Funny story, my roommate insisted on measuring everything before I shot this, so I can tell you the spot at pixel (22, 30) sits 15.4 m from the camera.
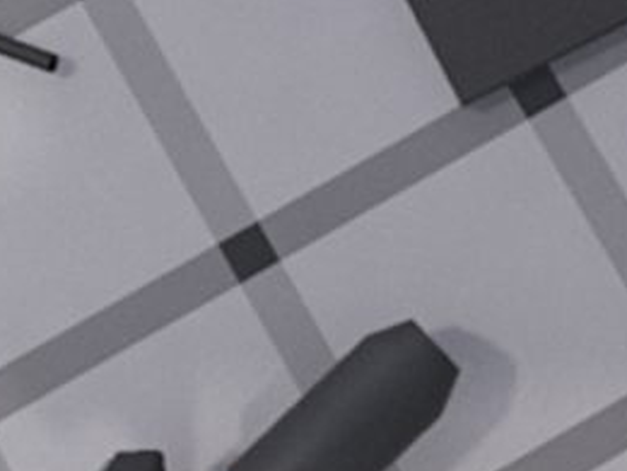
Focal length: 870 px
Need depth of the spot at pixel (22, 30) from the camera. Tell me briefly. That 15.4 m doesn't fit this picture. I'd estimate 15.4 cm.
